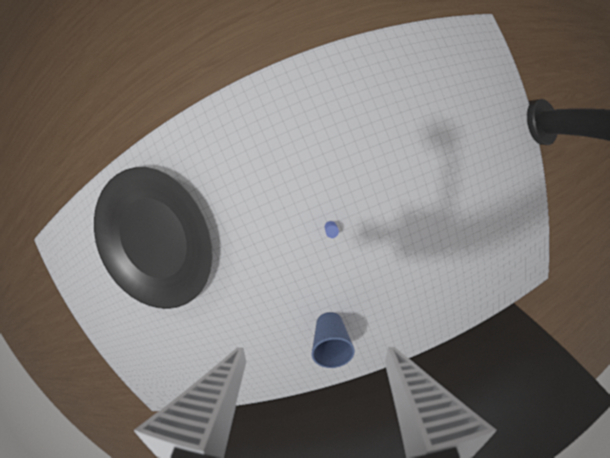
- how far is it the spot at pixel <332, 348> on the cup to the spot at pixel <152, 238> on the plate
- 35.3 cm
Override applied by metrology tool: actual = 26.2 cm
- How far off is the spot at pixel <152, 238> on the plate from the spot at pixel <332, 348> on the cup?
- 26.2 cm
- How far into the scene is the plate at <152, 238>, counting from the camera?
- 28.8 cm
